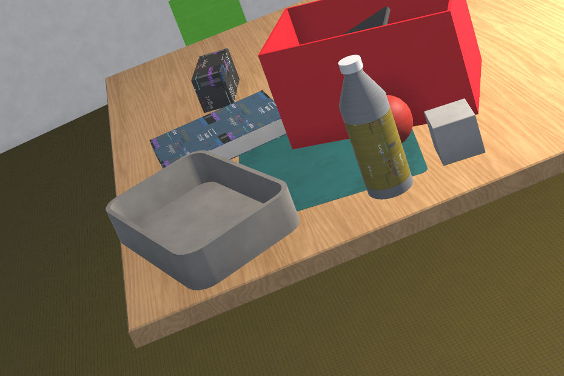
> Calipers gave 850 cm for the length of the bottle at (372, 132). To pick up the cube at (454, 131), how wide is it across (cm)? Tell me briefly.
Something like 6 cm.
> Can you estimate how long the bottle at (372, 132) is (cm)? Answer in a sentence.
About 20 cm, going by the photo. Is 850 cm a typo?
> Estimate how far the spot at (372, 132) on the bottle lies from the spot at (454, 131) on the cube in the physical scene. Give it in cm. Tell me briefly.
About 13 cm, straight-line.
